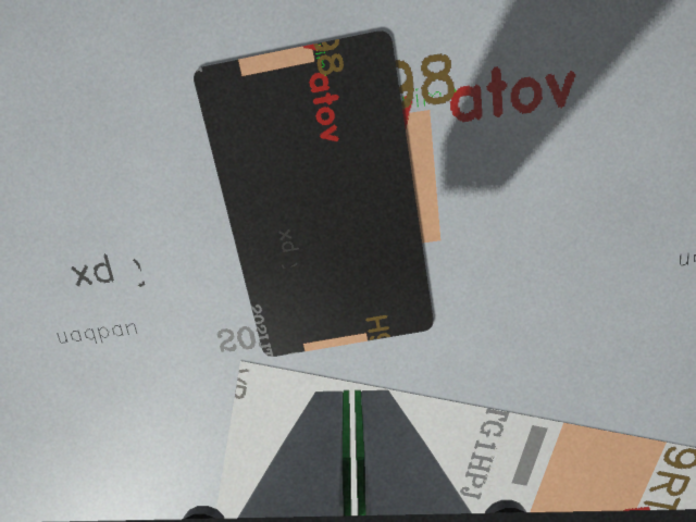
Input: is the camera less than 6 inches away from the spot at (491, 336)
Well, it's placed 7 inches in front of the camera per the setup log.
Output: Nope.
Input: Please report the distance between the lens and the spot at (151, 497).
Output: 7.8 inches.
